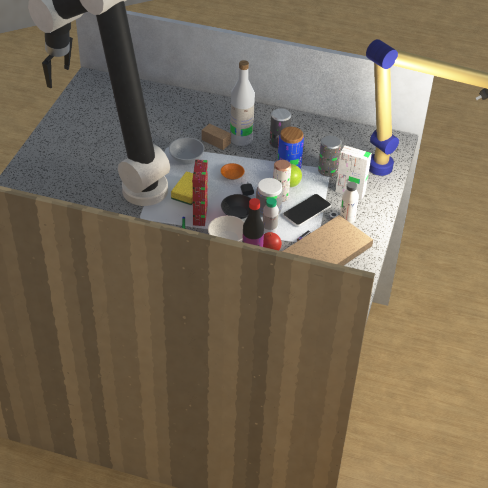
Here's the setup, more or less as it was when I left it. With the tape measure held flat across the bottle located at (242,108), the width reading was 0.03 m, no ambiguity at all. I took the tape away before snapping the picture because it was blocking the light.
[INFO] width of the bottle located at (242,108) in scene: 0.03 m
